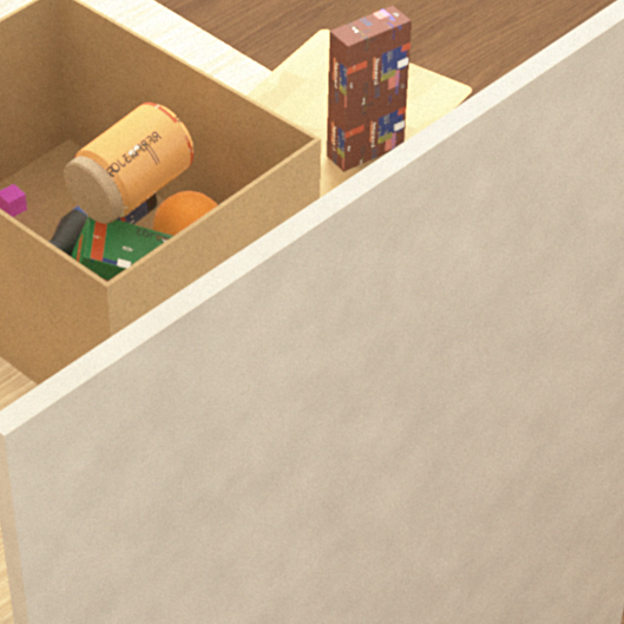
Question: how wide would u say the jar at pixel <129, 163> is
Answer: 0.08 m

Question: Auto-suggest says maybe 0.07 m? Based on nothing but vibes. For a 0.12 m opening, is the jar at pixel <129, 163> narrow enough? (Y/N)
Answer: Y

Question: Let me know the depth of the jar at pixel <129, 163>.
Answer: 1.95 m

